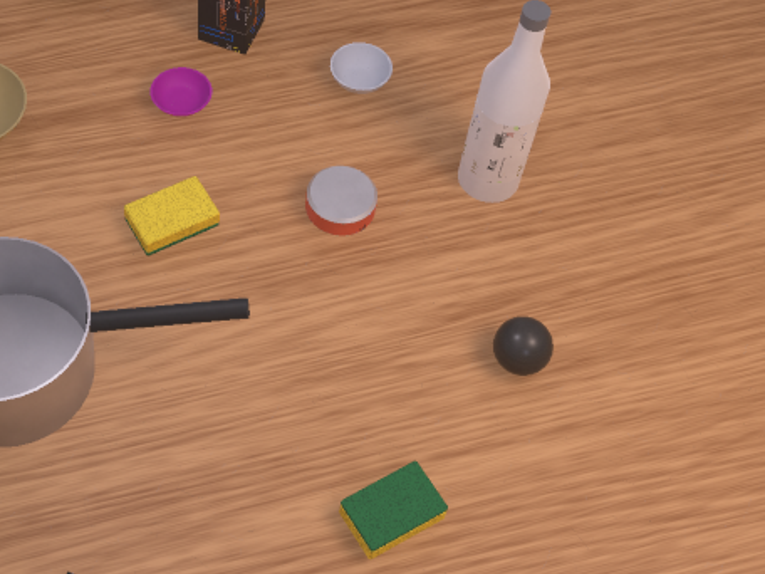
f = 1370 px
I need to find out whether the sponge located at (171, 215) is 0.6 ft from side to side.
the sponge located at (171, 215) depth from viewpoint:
5.3 ft
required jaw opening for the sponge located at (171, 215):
0.2 ft
